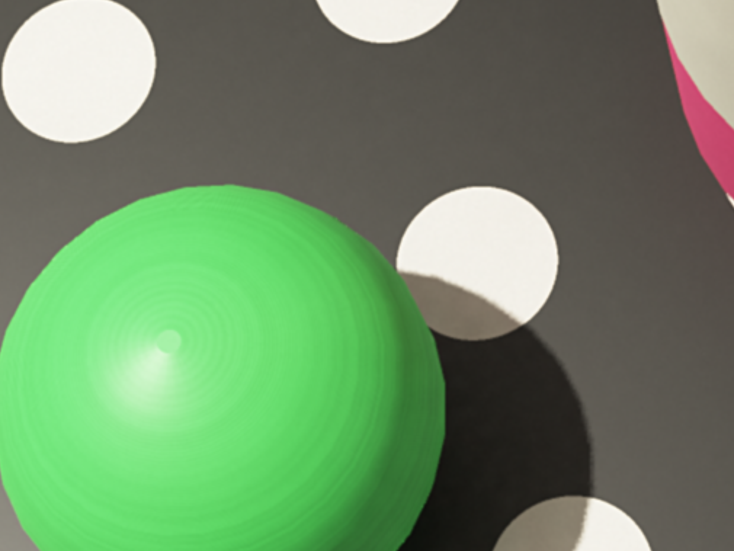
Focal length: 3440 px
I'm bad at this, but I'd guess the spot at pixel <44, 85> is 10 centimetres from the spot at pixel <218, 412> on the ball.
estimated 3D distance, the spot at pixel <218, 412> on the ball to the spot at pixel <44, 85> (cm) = 11.1
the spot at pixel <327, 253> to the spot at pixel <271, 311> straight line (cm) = 1.6
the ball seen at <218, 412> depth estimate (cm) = 47.7
